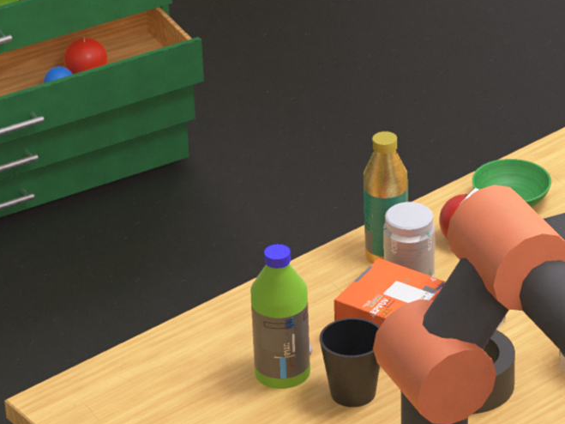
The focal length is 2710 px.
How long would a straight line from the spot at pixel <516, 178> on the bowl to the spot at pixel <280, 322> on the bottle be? 0.5m
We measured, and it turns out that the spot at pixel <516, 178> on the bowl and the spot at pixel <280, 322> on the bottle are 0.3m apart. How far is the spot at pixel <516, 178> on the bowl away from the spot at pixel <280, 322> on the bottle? 0.3m
